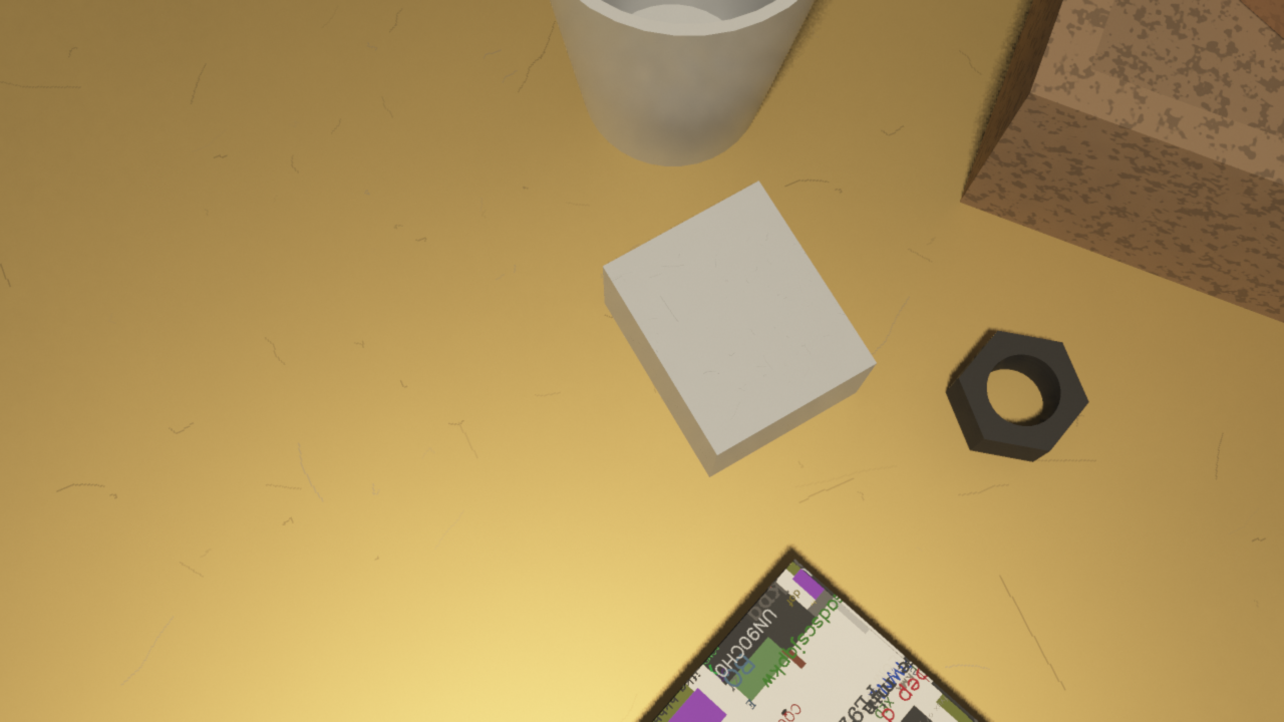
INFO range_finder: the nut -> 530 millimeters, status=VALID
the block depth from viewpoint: 501 millimeters
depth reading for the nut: 530 millimeters
